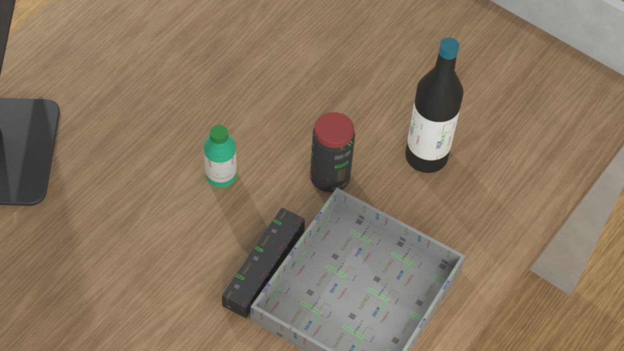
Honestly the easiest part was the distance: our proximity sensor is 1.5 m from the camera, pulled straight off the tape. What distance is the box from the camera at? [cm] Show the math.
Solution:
True span ≈ 5.0 cm
Edge pixels: (250, 253), (276, 270)
Span in the image = √((276 - 250)² + (270 - 253)²) = 31 px
Focal length ≈ 1170 px
Distance = focal length × true span / span in the image = 1170 × 5.0 / 31 = 188.7 cm
